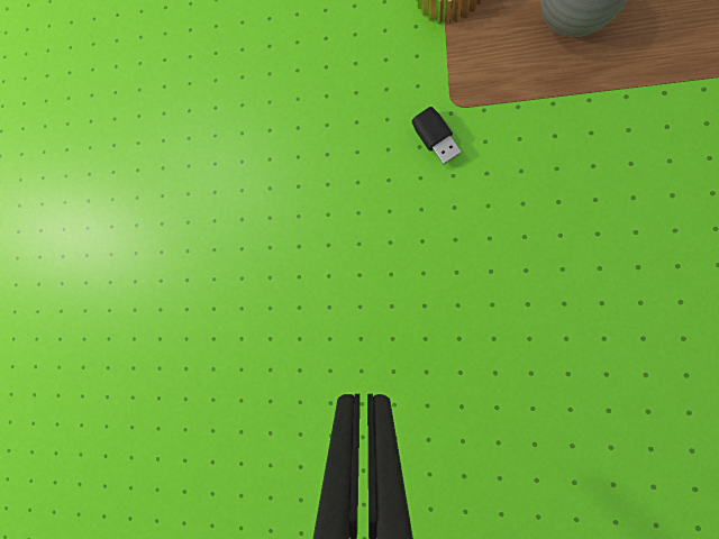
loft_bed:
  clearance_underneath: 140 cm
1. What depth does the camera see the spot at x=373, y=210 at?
The camera is 23.9 cm from the spot at x=373, y=210.
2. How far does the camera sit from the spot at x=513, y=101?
About 22.9 cm.
